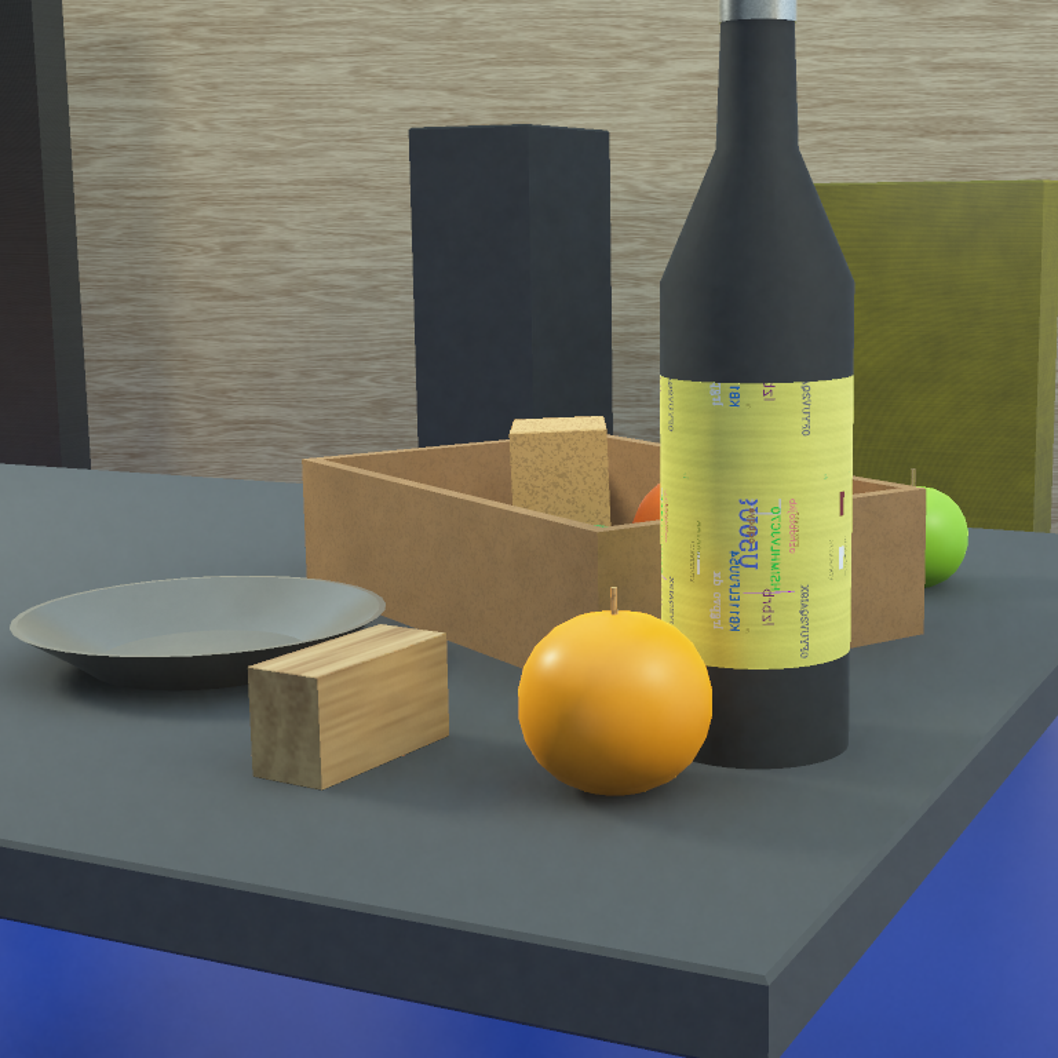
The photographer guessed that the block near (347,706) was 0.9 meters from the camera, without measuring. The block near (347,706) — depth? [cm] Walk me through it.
Physical span ≈ 5.4 cm
Edge pixels: (328, 640), (369, 769)
Span in pixels = √((369 − 328)² + (769 − 640)²) = 135 px
Focal length ≈ 1800 px
Depth = focal length × physical span / span in pixels = 1800 × 5.4 / 135 = 72.0 cm
